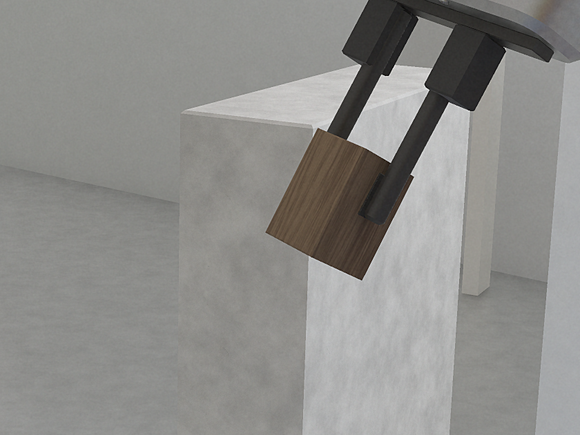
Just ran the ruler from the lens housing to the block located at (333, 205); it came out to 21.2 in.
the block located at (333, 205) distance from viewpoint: 21.2 in
